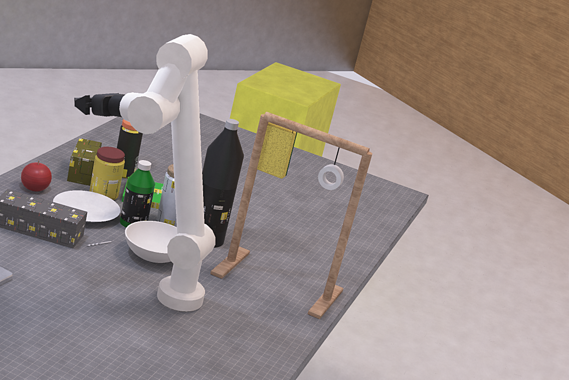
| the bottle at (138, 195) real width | 0.07 meters |
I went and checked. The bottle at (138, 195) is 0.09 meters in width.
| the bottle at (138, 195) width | 0.09 meters |
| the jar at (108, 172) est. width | 0.1 meters |
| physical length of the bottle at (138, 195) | 0.21 meters |
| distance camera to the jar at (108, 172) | 3.61 meters |
